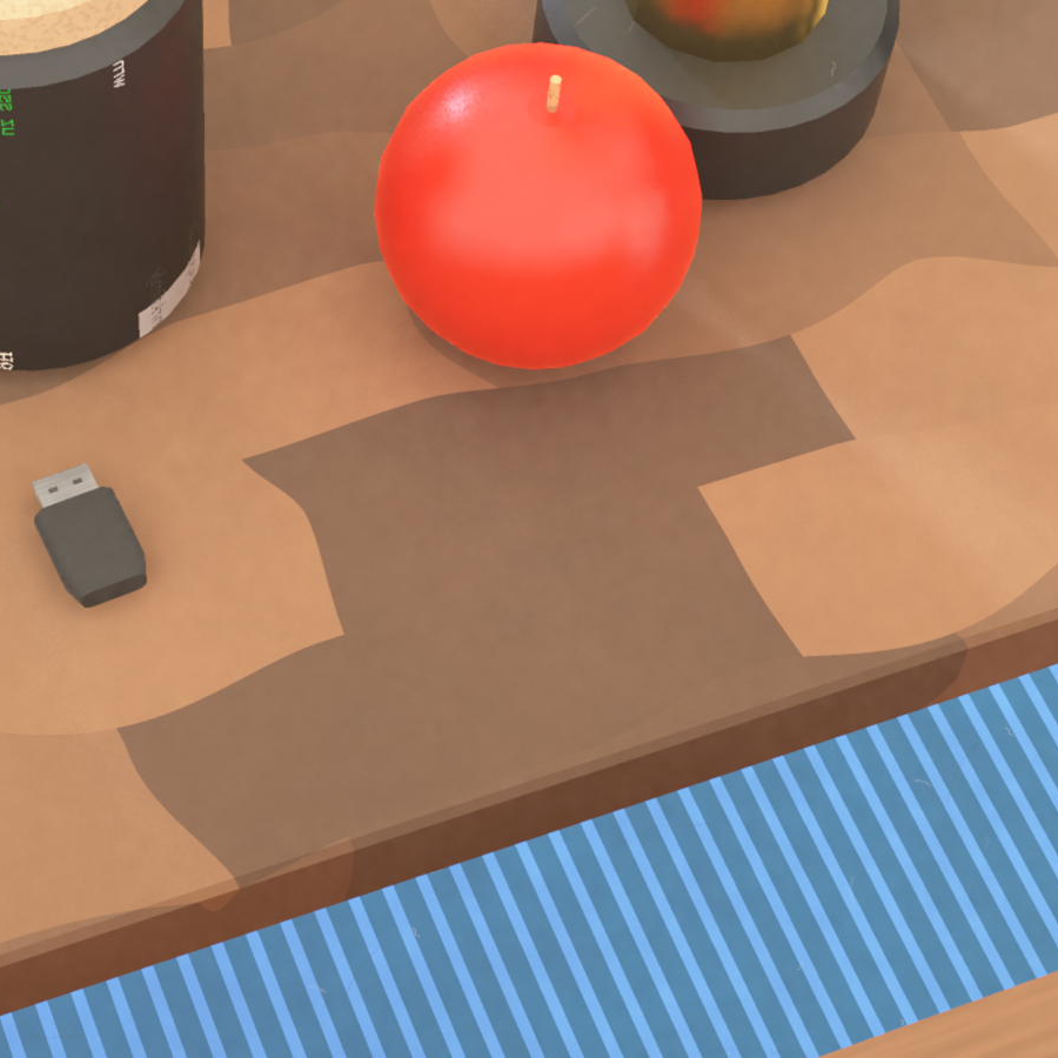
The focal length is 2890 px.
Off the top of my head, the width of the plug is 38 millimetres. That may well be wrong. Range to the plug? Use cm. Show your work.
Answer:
Real size ~ 2.1 cm
Opposite edges: (48, 553), (126, 516)
Apparent size = sqrt((126 - 48)**2 + (553 - 516)**2) = 86 px
Distance = focal length * real size / apparent size = 2890 * 2.1 / 86 = 70.6 cm
